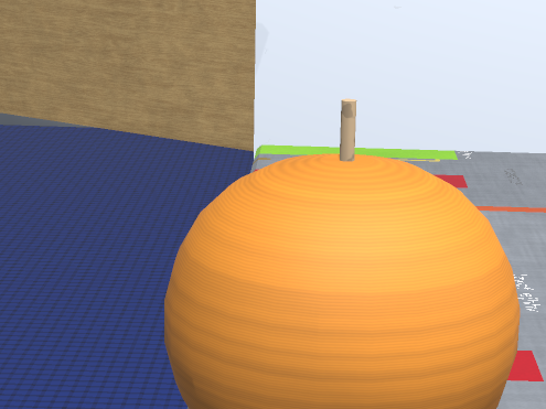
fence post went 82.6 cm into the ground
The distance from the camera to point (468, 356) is 21 cm.
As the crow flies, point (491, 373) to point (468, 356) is 0.8 cm.
